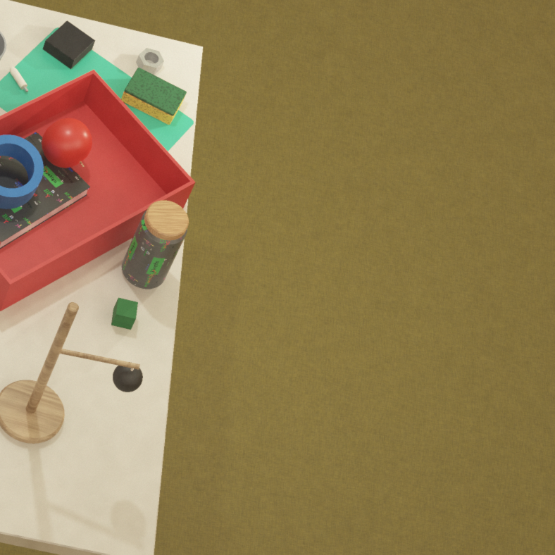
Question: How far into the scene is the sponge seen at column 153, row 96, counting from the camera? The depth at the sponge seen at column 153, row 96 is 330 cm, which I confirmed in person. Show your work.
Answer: Depth = 330.0 cm (from the question)
There's nothing to calculate: the depth is 330.0 cm.
